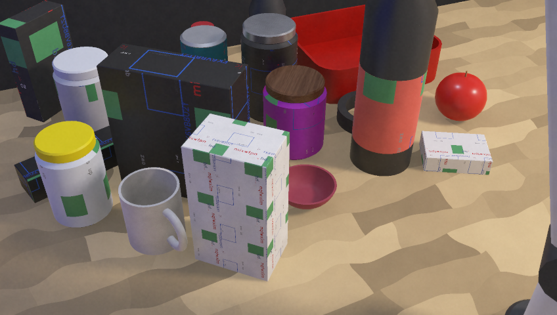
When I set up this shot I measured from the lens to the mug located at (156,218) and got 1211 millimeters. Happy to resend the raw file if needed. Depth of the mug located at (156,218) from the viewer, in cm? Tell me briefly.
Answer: 121.1 centimeters from the camera.
